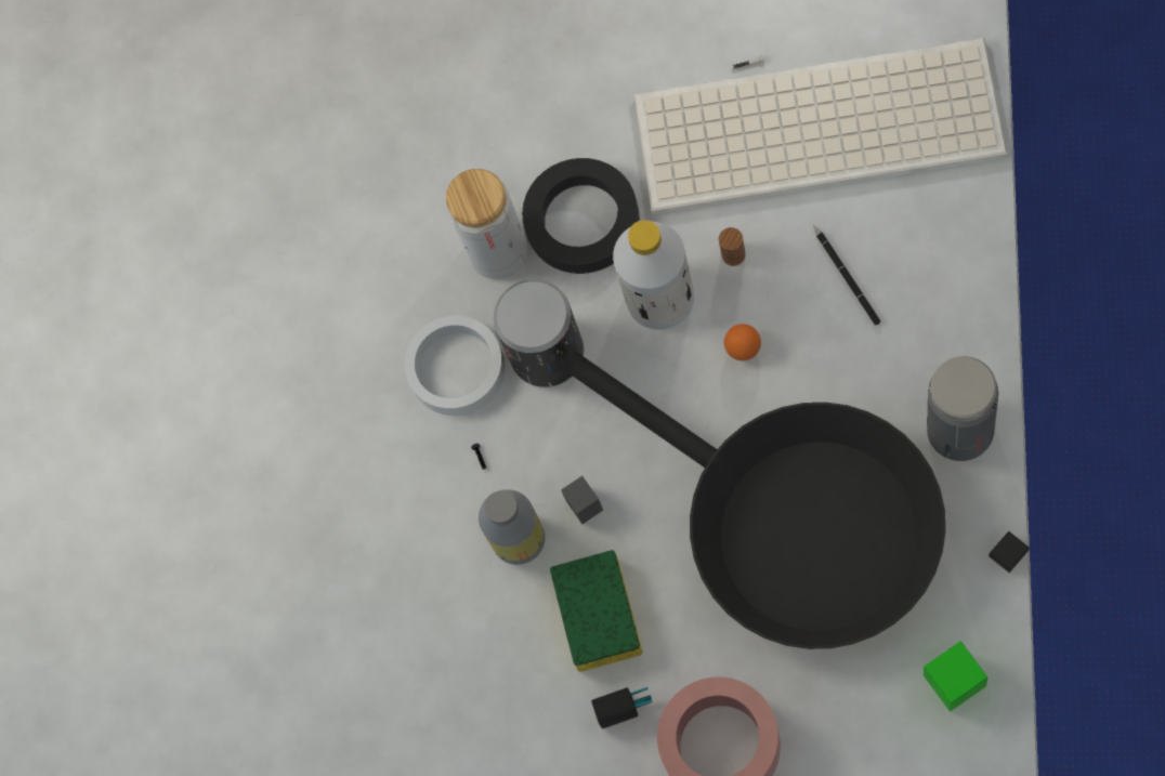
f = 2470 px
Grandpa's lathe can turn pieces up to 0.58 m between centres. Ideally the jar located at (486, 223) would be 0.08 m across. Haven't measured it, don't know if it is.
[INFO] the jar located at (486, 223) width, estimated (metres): 0.06
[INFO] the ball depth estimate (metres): 2.39
